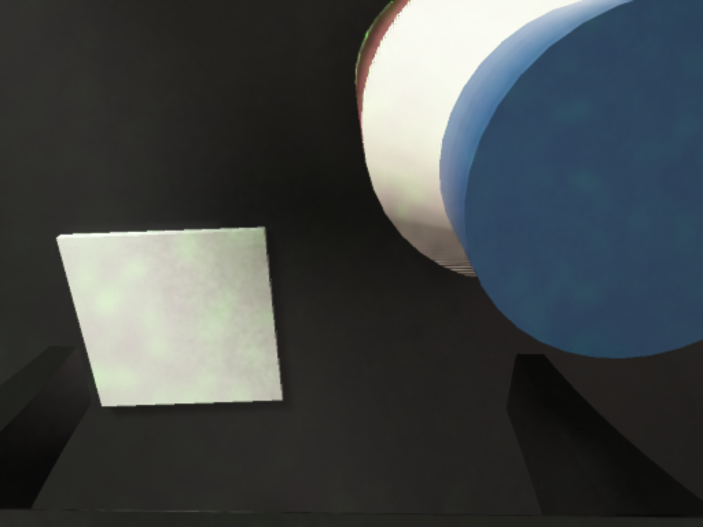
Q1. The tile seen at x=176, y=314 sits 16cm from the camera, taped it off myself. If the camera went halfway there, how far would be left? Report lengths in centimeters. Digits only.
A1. 8

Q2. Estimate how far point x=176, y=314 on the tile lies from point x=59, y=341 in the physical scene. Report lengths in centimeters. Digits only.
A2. 3.9

